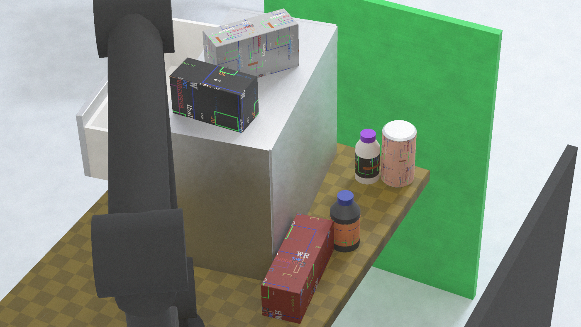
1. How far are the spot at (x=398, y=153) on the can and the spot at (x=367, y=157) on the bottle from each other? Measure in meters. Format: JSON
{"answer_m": 0.06}
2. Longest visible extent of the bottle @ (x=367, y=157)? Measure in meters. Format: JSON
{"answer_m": 0.11}
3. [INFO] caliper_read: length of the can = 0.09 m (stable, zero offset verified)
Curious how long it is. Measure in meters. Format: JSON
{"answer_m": 0.09}
